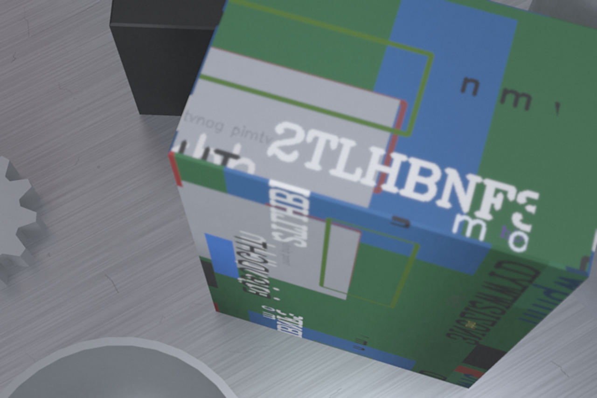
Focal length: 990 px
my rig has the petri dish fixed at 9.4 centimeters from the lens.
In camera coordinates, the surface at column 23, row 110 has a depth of 41.6 centimeters.
